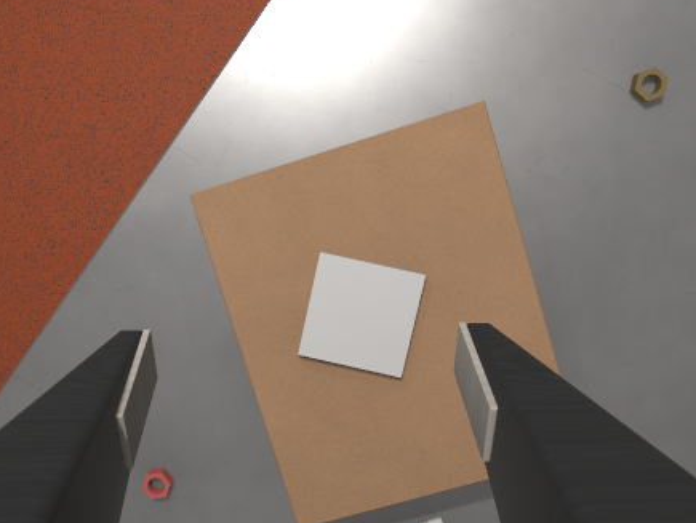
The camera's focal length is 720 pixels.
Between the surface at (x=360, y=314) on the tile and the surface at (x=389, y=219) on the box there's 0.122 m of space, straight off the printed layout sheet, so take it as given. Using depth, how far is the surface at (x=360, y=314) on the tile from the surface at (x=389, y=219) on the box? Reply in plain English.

Using the given value, 0.122 m.

